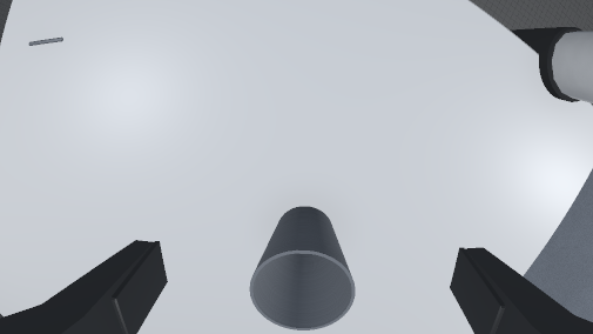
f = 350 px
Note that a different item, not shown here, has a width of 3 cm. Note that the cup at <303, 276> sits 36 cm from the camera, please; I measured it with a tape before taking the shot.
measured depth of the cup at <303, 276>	36 cm
